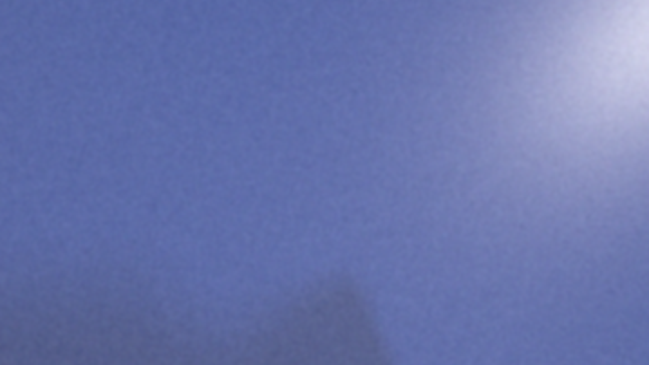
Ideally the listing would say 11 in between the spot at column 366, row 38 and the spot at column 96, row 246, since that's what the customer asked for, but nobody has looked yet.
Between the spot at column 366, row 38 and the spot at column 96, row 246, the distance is 3.5 in.
